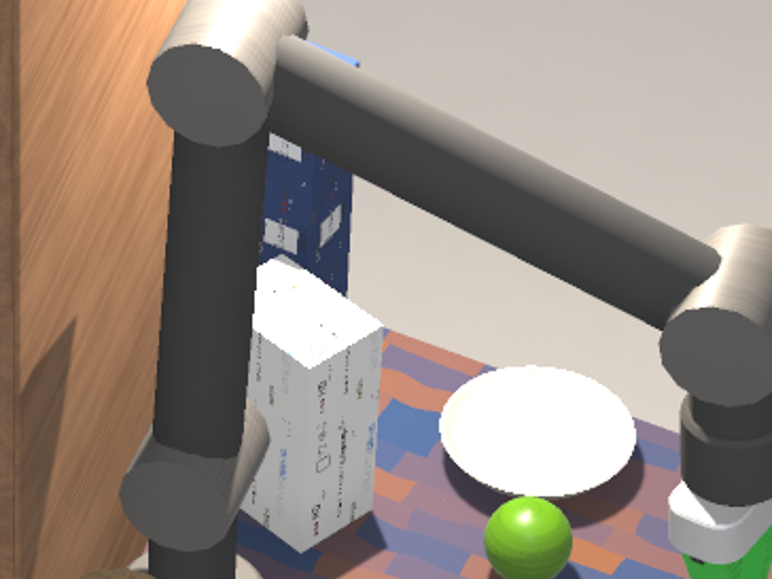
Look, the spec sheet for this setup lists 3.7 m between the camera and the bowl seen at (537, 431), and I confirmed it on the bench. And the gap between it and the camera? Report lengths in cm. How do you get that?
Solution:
Depth = 370.0 cm, as given
No estimate is needed, so the answer is 370.0 cm.
